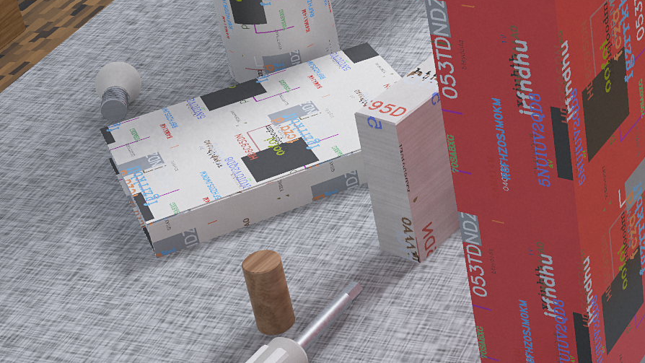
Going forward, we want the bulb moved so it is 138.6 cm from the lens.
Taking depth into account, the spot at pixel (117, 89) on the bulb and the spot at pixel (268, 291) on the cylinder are 26.6 cm apart.
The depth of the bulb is 86.7 cm.
